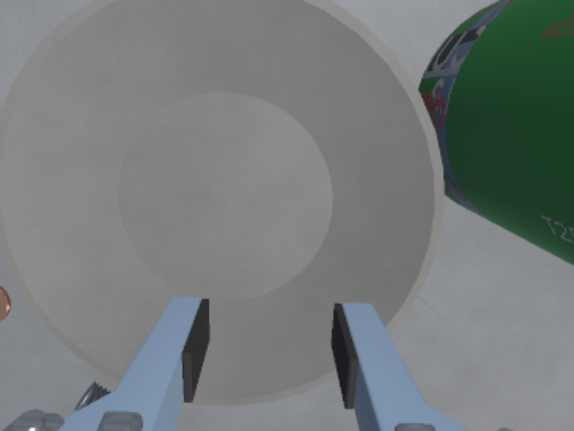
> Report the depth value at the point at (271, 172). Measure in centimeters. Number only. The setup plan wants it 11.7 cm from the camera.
13.6
